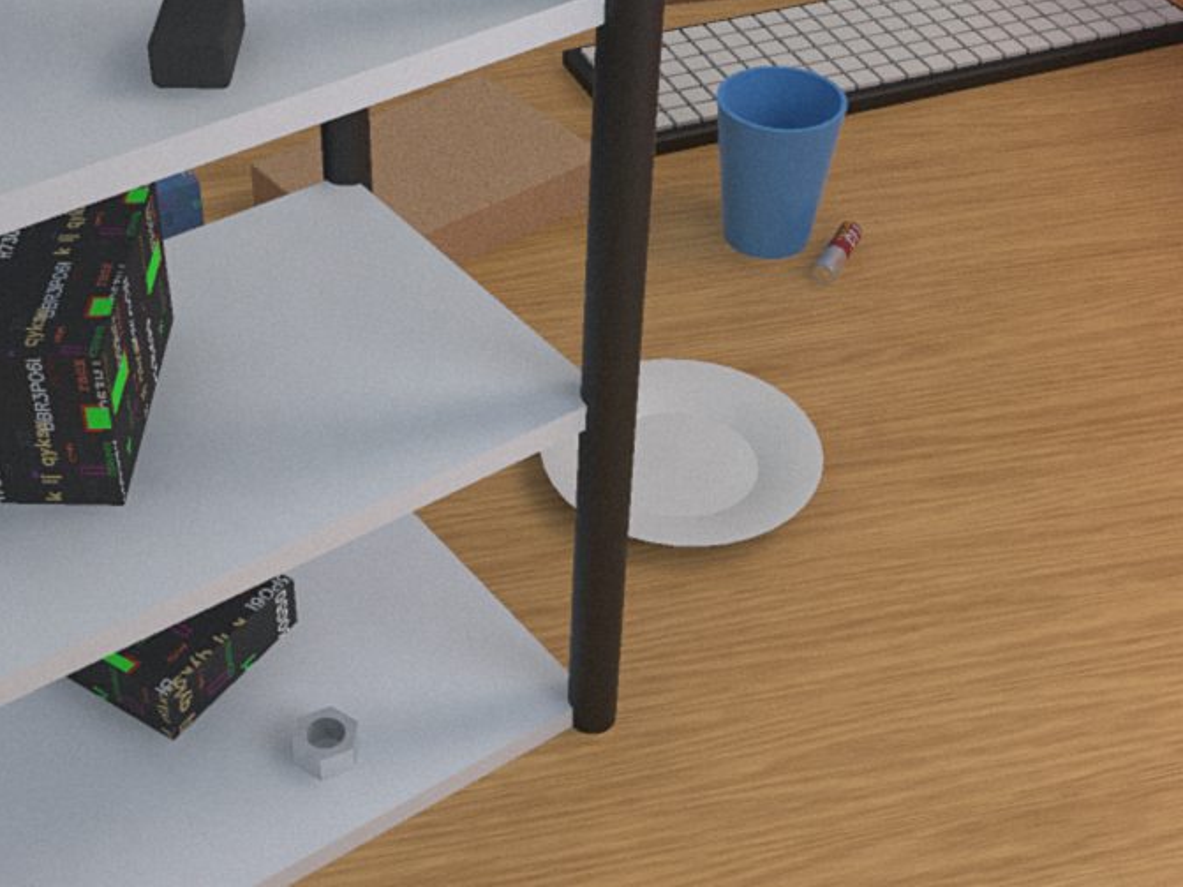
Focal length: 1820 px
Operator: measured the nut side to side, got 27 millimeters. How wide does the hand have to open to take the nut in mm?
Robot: 27 millimeters.
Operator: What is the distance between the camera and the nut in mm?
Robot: Approx. 748 millimeters.
